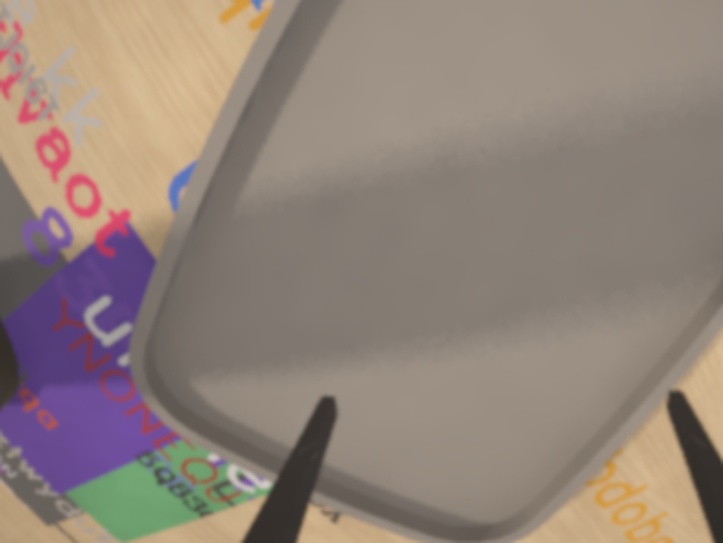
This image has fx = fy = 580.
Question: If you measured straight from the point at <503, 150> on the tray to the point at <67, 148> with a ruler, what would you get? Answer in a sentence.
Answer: That's roughly 17.2 cm.

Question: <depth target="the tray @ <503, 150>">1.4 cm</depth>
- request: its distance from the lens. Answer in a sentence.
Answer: About 18.7 cm, going by the photo. Is 1.4 cm a typo?

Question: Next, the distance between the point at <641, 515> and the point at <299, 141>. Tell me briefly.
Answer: Around 24.8 cm, point to point.

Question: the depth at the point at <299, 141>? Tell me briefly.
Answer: 19.6 cm.

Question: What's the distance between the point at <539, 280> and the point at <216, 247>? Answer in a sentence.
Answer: It comes to 12.1 cm.

